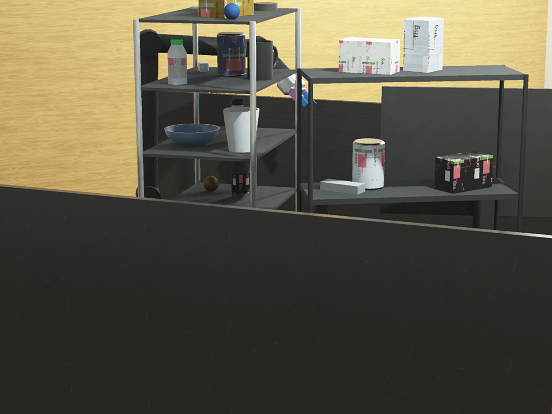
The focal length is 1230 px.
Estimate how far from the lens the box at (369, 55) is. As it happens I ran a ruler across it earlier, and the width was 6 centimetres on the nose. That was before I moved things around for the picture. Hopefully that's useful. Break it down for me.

True size ≈ 6.0 cm (given)
Opposite edges: (368, 73), (369, 38)
Size in the image = sqrt((369 - 368)^2 + (73 - 38)^2) = 35 px
Distance from the camera = focal length * true size / size in the image = 1230 * 6.0 / 35 = 210.9 cm
